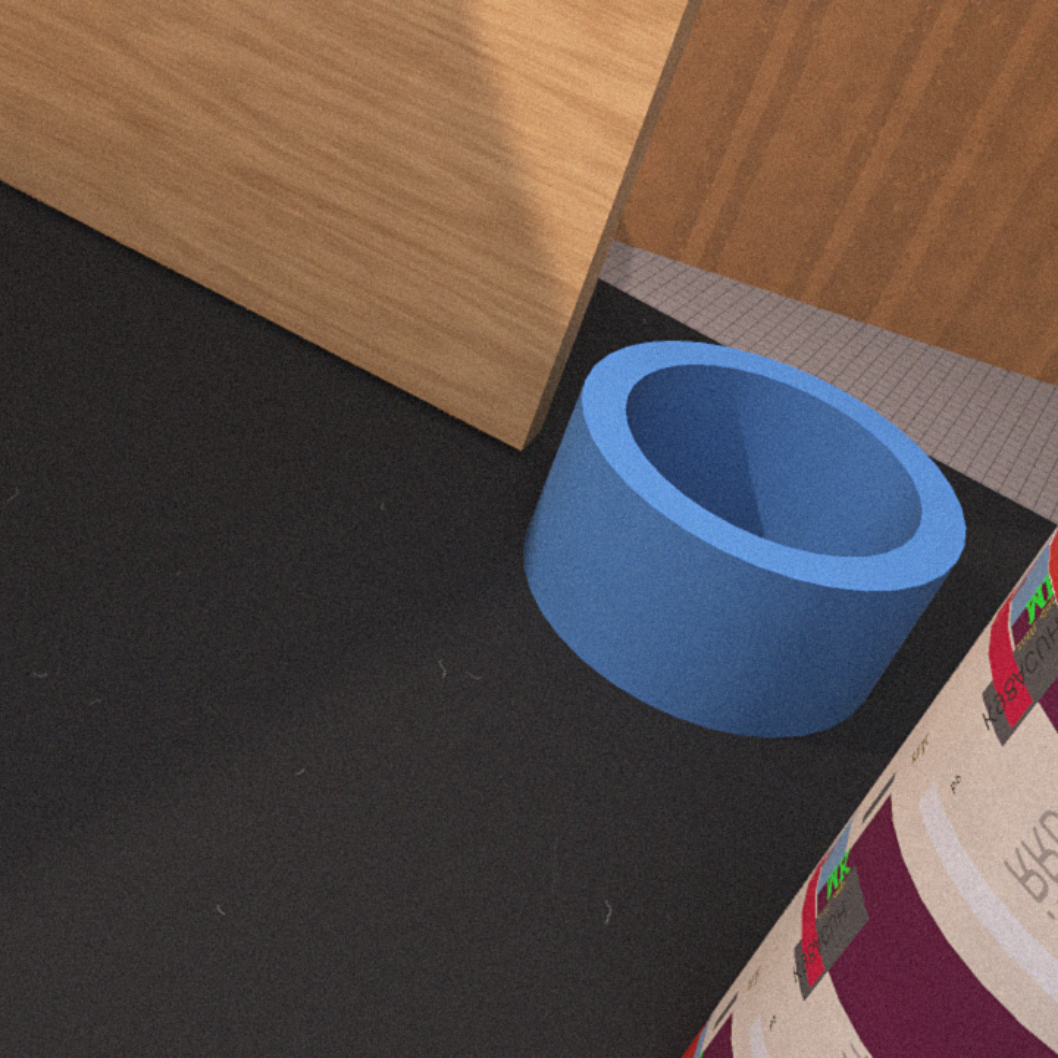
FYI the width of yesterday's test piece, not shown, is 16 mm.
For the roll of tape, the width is 91 mm.
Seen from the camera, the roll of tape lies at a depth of 287 mm.
